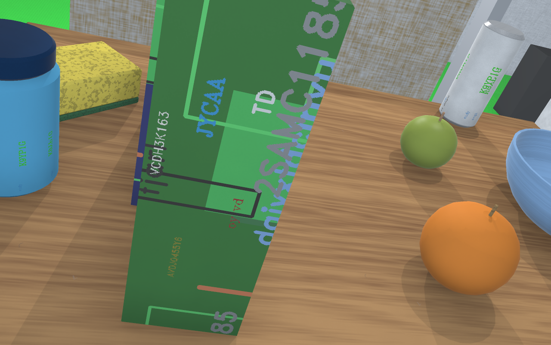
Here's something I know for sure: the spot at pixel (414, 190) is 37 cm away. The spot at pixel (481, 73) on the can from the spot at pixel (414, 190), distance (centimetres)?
approximately 16.4 cm
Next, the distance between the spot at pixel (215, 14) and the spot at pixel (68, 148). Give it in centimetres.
approximately 20 cm
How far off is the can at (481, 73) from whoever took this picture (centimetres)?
approximately 45.8 cm
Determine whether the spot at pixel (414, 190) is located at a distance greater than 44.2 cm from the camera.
no
